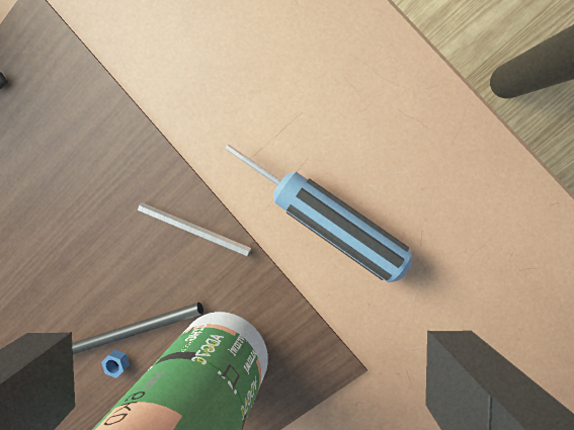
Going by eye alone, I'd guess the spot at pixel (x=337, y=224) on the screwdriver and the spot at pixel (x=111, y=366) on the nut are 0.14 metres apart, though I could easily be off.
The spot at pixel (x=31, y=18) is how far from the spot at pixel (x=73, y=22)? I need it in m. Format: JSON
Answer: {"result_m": 0.025}
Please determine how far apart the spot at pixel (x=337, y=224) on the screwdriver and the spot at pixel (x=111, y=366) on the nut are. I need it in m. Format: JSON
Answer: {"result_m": 0.166}
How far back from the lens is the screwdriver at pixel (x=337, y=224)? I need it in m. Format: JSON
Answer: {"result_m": 0.177}
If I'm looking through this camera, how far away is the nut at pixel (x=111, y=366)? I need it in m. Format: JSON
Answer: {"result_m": 0.233}
